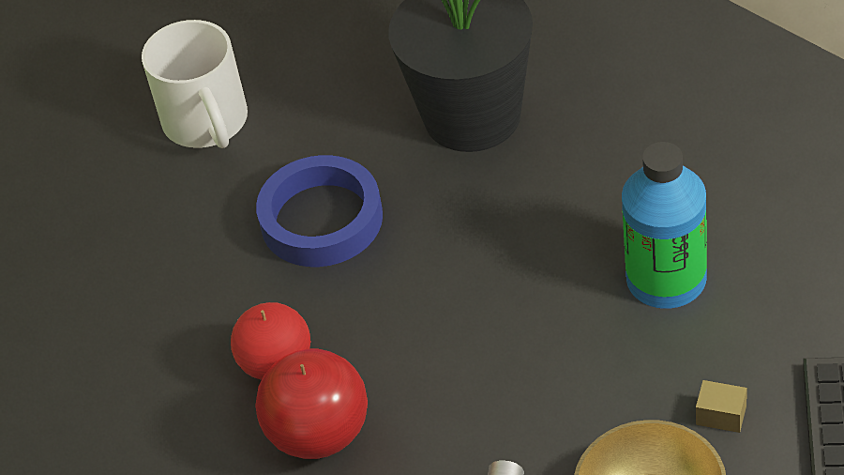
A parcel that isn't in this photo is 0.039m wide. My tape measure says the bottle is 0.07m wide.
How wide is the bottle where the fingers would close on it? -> 0.07m
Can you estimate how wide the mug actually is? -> 0.08m
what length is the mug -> 0.12m
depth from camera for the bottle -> 1.76m
